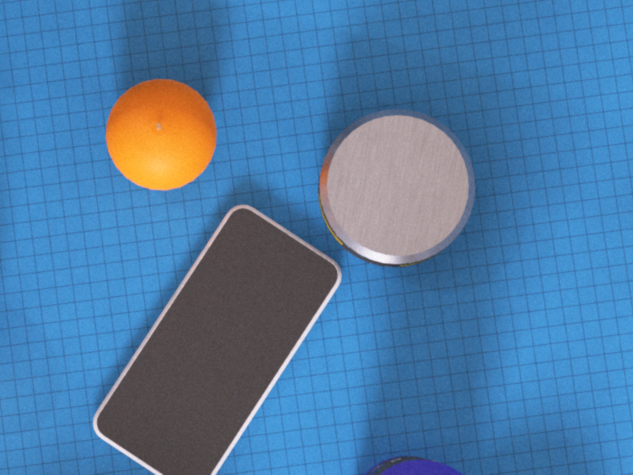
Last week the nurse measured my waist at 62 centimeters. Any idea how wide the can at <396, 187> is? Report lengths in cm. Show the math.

Depth ≈ 117.9 cm
Edges: (340, 243), (451, 132)
Apparent span = sqrt((451 - 340)^2 + (243 - 132)^2) = 157 px
Focal length ≈ 2170 px
True span = depth * apparent span / focal length = 117.9 * 157 / 2170 = 8.5 cm
